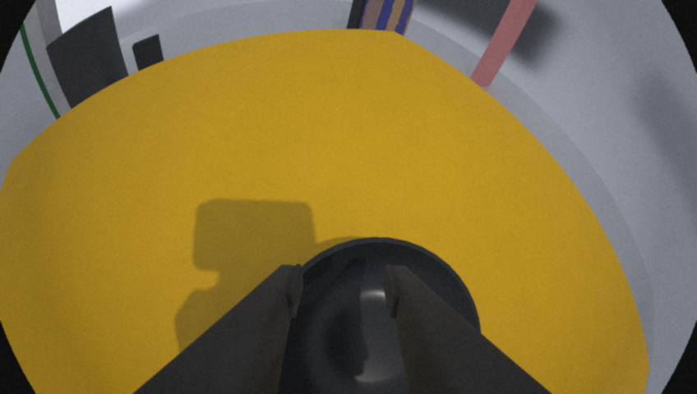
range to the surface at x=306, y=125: 0.19 m
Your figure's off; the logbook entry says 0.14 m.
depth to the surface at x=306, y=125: 0.14 m
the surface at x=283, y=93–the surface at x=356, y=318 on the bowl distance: 0.15 m
